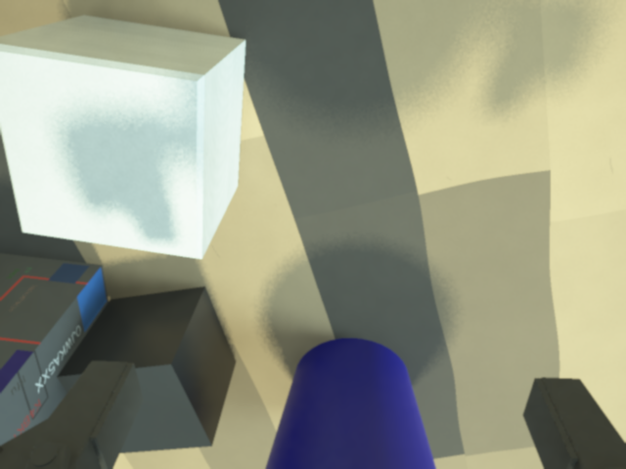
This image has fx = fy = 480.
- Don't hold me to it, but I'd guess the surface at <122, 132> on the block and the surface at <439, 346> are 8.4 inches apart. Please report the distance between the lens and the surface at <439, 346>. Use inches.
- 9.5 inches
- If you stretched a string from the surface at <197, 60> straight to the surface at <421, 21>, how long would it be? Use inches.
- 3.1 inches
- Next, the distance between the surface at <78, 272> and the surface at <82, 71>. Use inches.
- 4.9 inches
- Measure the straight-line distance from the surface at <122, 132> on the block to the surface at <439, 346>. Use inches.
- 7 inches
